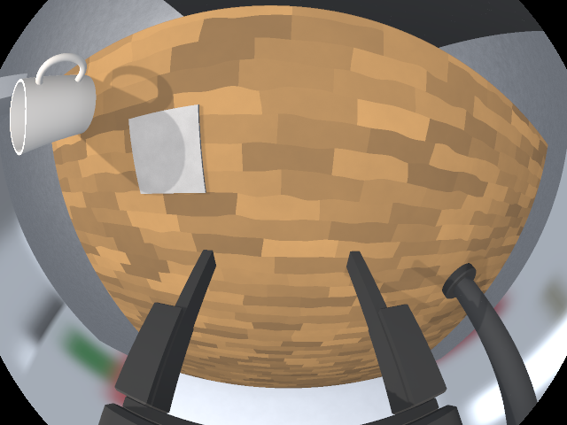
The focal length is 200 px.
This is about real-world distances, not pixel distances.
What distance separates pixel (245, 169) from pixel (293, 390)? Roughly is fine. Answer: ~36 inches
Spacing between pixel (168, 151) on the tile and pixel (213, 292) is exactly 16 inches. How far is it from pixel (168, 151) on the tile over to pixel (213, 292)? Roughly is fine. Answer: 16 inches
